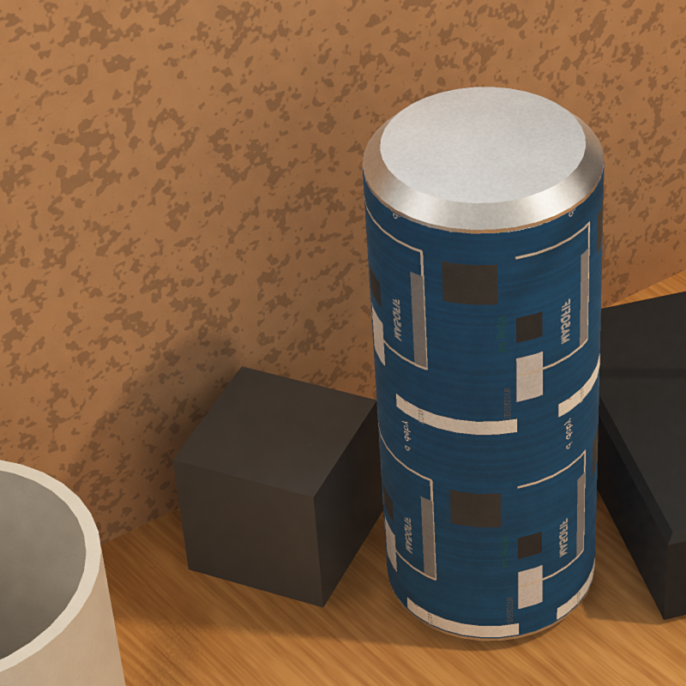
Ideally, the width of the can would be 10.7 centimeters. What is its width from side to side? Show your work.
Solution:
Depth: about 50.7 cm
Edges: (375, 363), (598, 363)
Apparent span = 598 - 375 = 223 px
Focal length: about 2200 px
Physical span = depth * apparent span / focal length = 50.7 * 223 / 2200 = 5.1 cm
